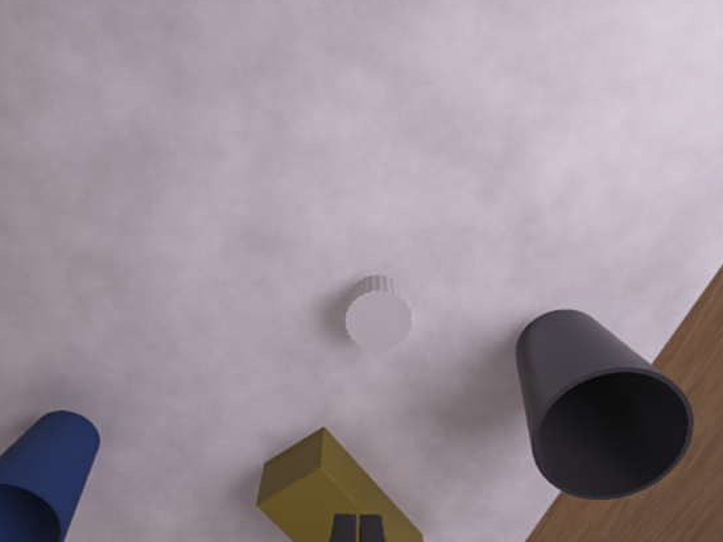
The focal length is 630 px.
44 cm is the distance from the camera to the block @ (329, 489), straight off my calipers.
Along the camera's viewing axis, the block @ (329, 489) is 44 cm out.
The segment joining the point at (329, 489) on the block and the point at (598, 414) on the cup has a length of 19 cm.
